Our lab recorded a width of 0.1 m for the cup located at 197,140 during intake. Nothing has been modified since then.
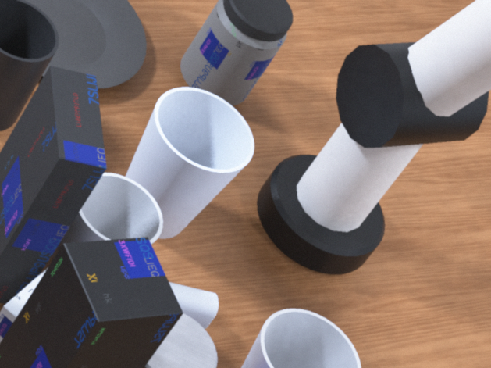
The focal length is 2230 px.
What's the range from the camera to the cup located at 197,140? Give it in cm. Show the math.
Actual size ≈ 10.0 cm (as stated)
Edges: (145, 189), (229, 104)
Apparent size = √((229 - 145)² + (189 - 104)²) = 120 px
Depth = focal length × actual size / apparent size = 2230 × 10.0 / 120 = 185.8 cm
